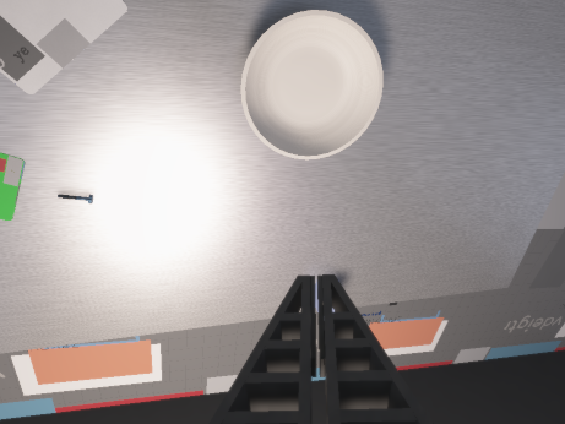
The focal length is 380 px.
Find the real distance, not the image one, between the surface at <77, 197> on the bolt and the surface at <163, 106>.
3.8 inches.

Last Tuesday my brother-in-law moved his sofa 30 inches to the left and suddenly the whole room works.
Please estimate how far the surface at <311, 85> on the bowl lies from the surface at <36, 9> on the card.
6.8 inches.

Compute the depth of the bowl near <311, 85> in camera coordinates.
11 inches.

